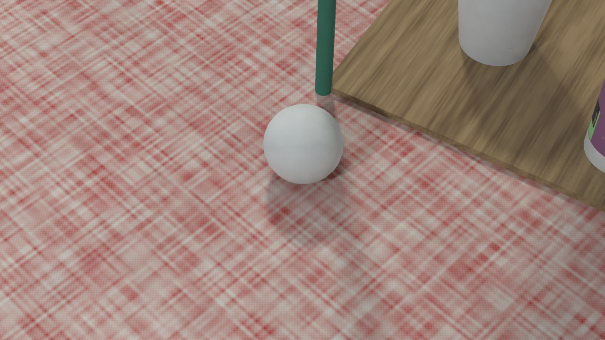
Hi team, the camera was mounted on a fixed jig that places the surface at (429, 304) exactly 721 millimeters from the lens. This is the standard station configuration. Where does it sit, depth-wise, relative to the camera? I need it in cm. 72.1
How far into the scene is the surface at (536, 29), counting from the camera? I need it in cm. 83.1
